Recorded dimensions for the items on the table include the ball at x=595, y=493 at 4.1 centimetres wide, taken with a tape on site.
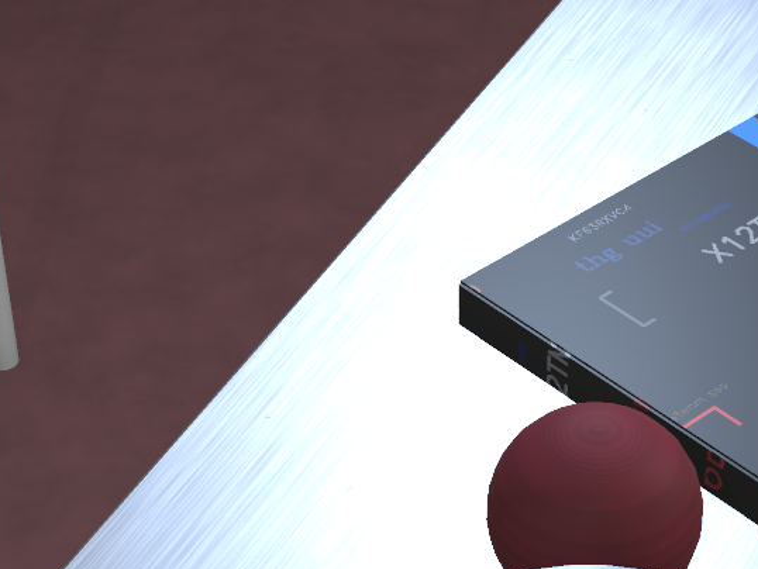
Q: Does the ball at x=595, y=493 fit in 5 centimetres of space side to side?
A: yes
